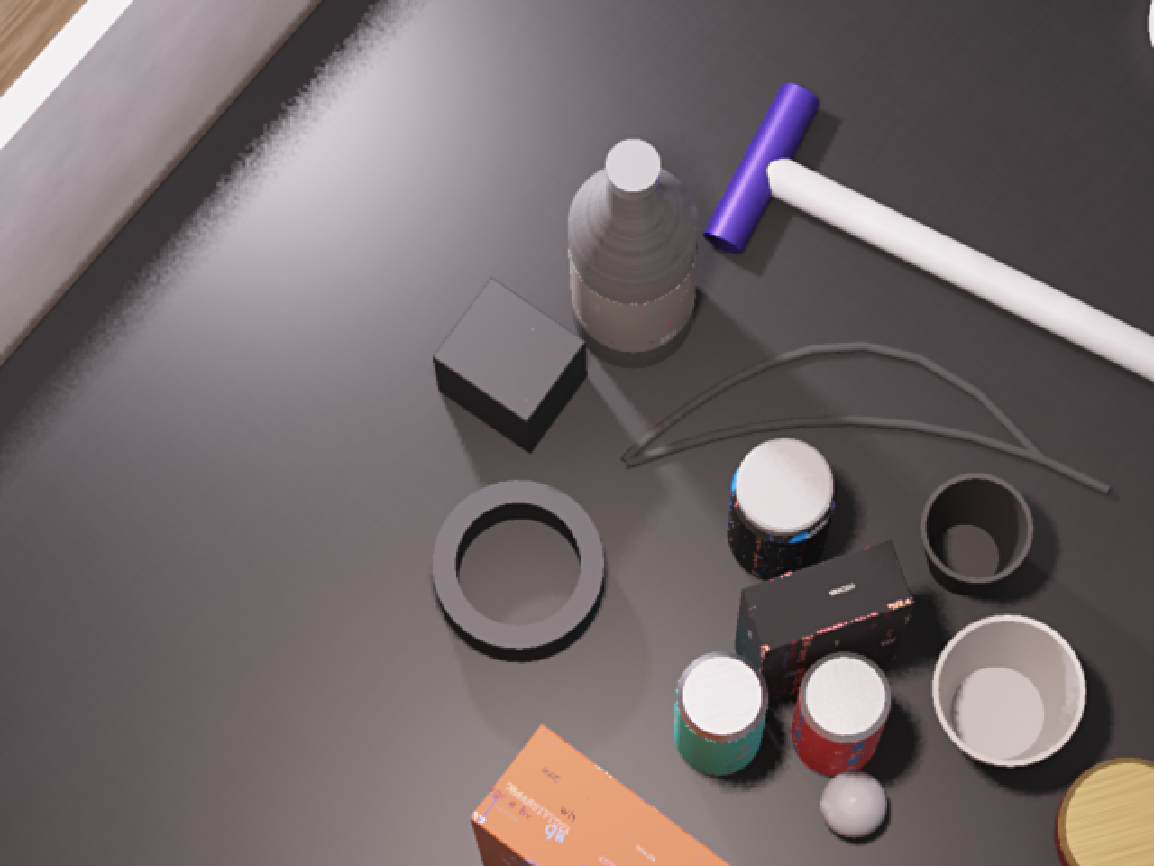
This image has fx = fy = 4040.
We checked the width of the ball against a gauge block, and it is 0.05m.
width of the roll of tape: 0.13m
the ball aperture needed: 0.05m
